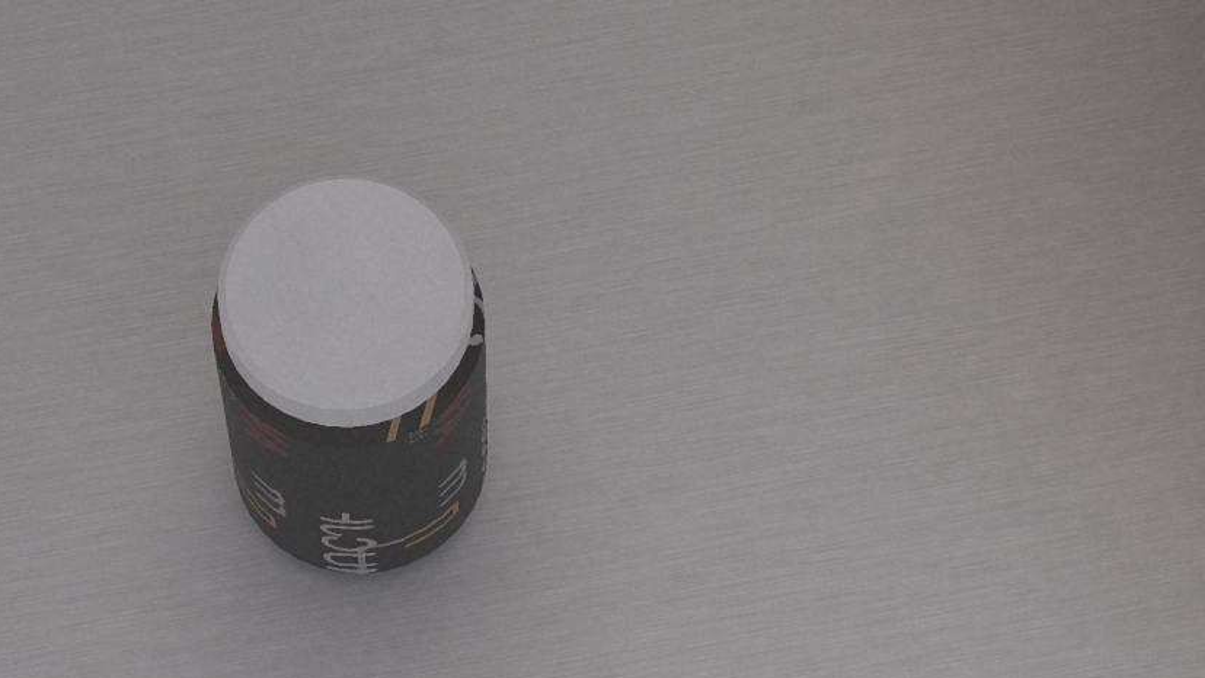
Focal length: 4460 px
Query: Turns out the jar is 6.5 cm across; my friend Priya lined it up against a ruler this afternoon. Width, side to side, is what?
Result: Measured across, the jar comes to 6.5 cm.
